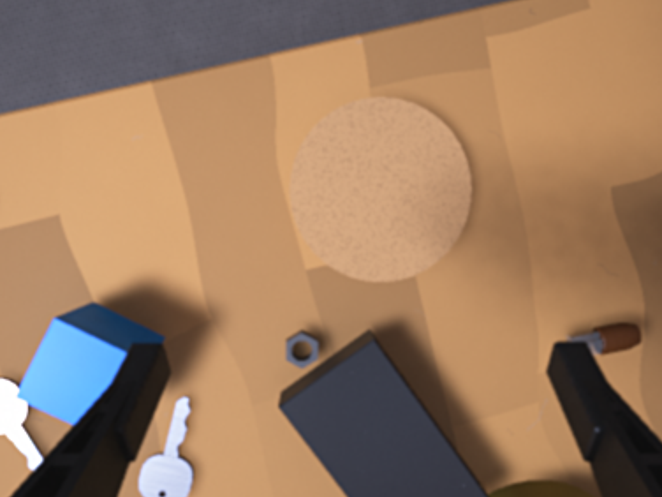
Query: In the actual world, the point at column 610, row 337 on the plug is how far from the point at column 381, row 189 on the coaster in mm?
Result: approximately 141 mm
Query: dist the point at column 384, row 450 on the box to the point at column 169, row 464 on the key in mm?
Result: approximately 112 mm
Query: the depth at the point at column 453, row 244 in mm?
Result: approximately 264 mm
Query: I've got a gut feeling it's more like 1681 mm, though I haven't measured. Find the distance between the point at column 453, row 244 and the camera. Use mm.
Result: approximately 264 mm
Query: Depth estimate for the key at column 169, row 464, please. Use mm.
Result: approximately 268 mm
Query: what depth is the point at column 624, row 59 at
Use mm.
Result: approximately 264 mm
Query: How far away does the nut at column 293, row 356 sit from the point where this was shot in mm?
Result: approximately 262 mm
